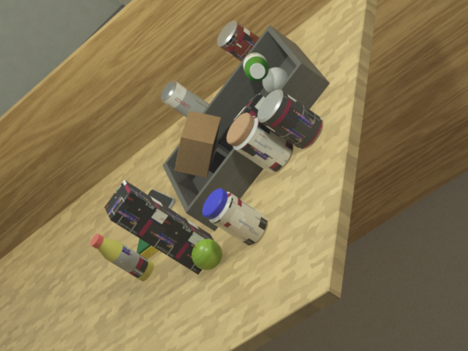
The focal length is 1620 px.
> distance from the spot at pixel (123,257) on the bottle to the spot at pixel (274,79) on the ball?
0.49m
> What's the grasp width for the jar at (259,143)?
0.07m
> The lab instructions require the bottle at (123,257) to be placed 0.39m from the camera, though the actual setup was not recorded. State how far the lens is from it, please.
3.39m
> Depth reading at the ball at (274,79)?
3.32m
